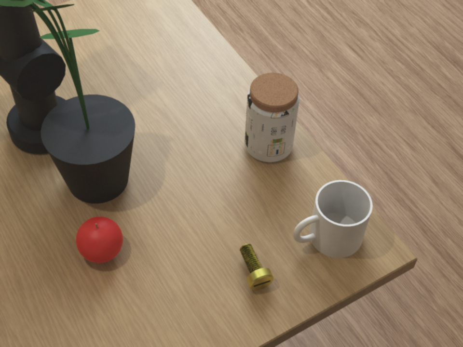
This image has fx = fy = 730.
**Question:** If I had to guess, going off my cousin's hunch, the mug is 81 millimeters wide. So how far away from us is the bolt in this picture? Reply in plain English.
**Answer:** I'd say 1050 millimeters.

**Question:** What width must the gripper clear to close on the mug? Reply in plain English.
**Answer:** 83 millimeters or so.

